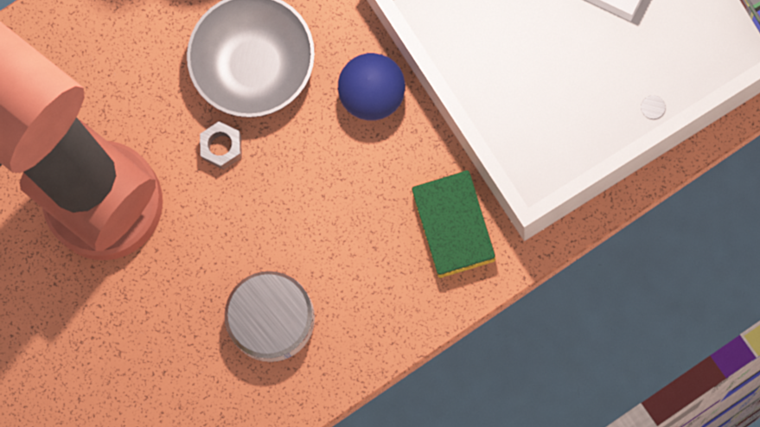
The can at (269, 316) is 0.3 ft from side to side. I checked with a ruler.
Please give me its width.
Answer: 0.3 ft
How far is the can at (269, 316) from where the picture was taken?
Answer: roughly 7.5 ft
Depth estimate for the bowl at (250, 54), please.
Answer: roughly 7.8 ft
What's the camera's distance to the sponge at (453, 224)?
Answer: roughly 7.6 ft
